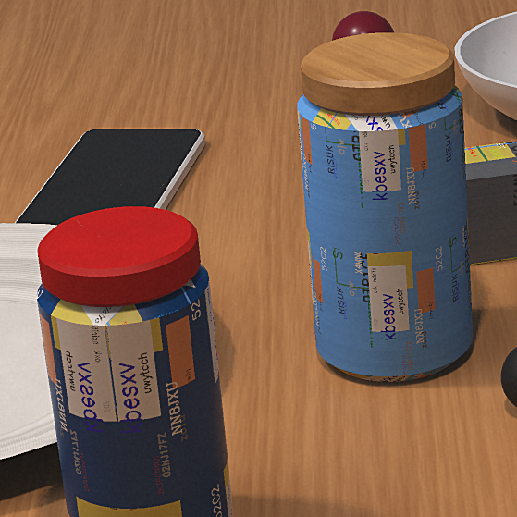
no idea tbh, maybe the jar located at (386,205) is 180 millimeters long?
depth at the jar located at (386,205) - 848 millimeters.
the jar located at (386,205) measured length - 151 millimeters.
